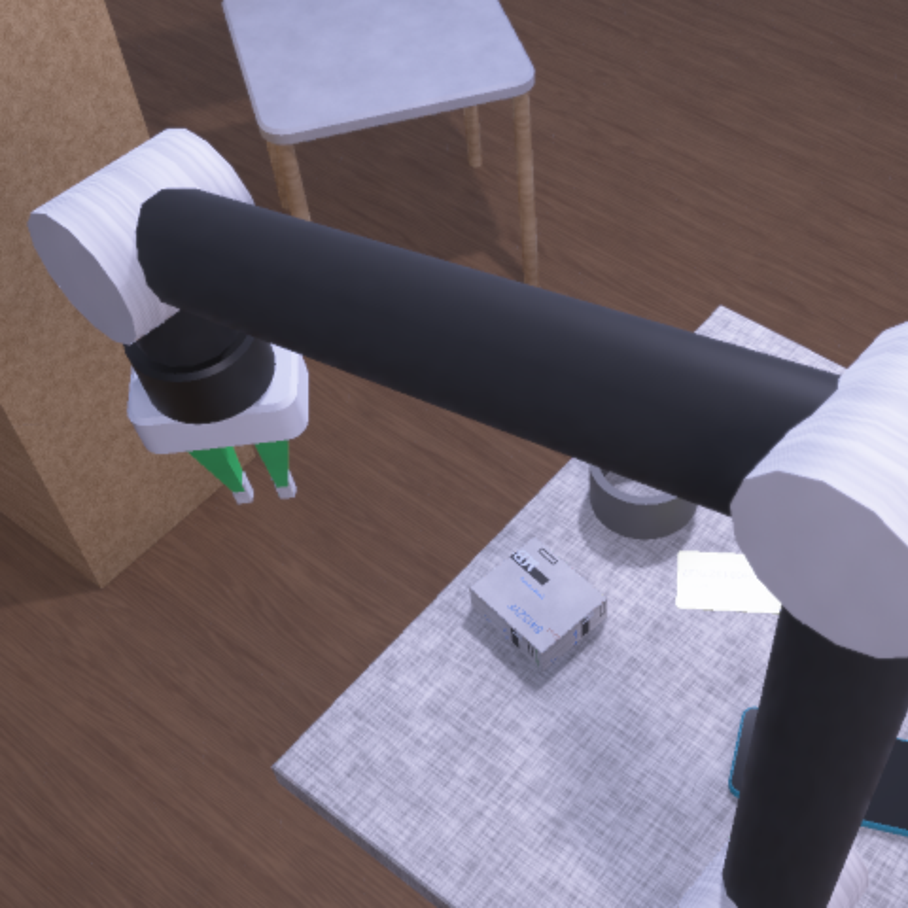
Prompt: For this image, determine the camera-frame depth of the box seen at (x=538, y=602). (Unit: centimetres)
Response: 100 cm

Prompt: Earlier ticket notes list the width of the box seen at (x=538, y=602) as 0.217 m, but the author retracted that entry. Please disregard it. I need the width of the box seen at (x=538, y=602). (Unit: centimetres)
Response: 8.5 cm

